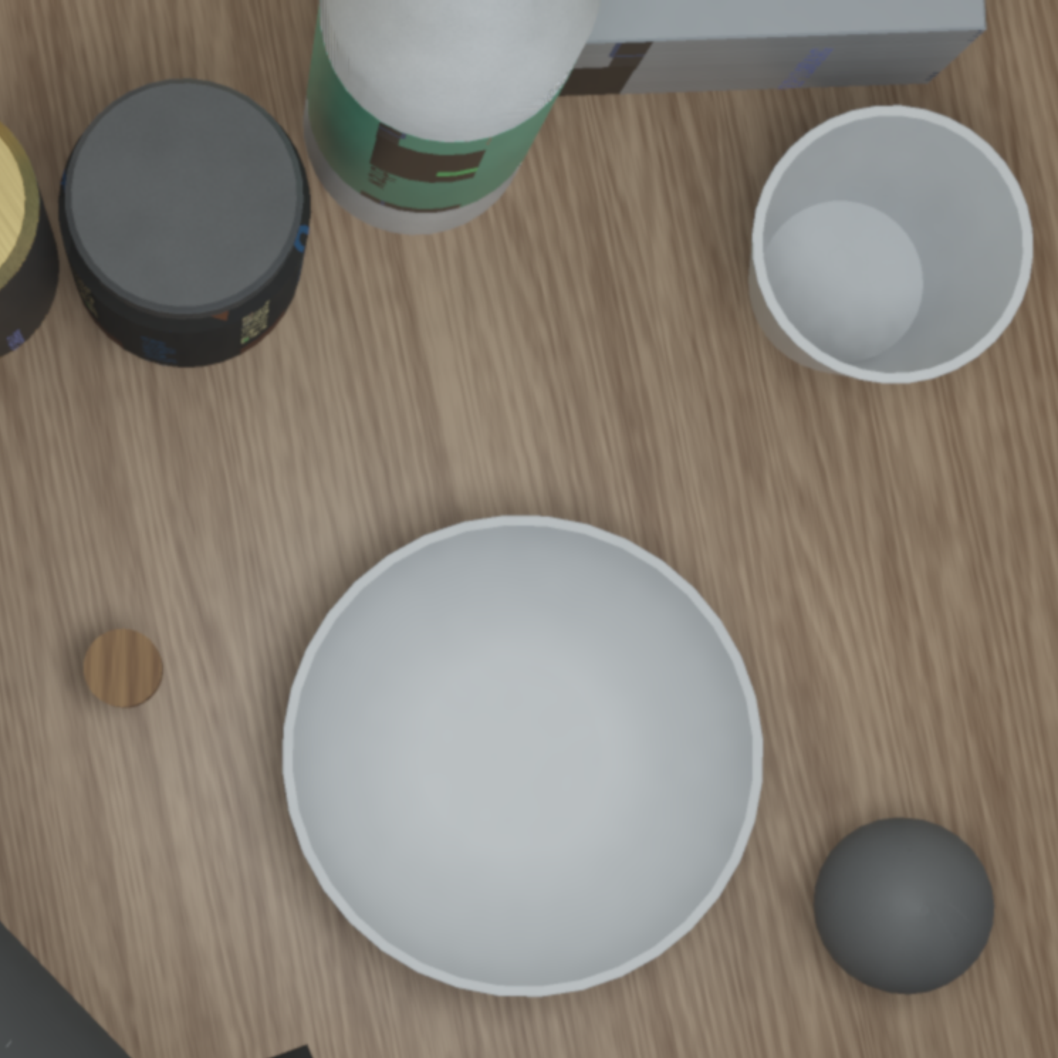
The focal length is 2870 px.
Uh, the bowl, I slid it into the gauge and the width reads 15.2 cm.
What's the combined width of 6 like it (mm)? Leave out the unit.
912
